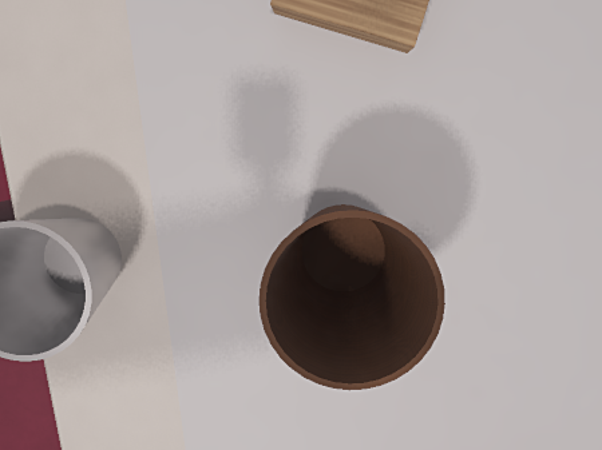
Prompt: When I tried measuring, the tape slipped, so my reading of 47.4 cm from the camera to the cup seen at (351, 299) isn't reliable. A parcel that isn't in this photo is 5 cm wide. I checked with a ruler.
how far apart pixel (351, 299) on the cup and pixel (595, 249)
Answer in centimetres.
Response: 14.9

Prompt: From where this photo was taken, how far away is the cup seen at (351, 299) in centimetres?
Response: 36.3

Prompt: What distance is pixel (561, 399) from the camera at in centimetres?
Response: 38.7

